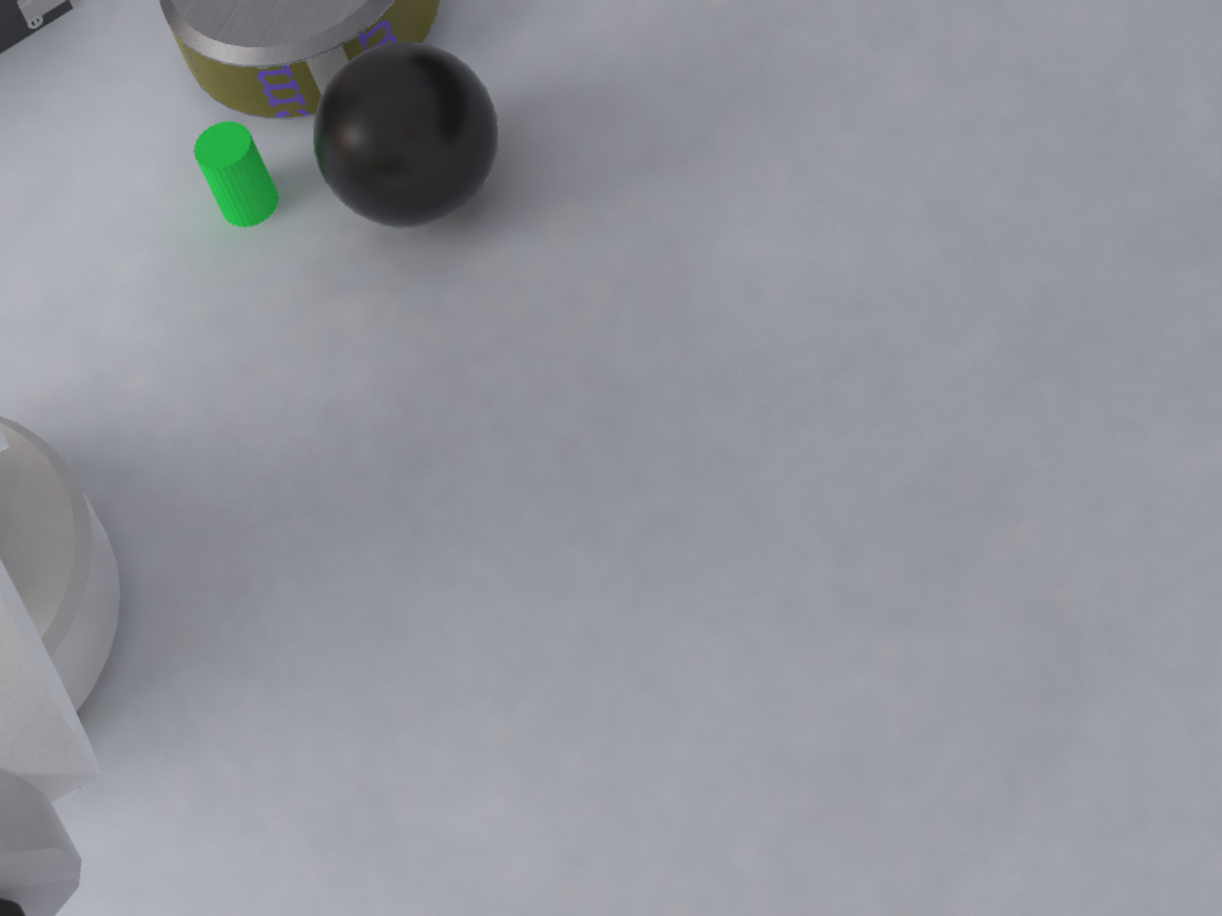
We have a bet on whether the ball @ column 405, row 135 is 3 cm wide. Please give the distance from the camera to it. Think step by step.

Real size ≈ 5.5 cm
Edges: (314, 134), (497, 134)
Size in pixels = 497 − 314 = 183 px
Focal length ≈ 6290 px
Distance = focal length × real size / size in pixels = 6290 × 5.5 / 183 = 189.0 cm
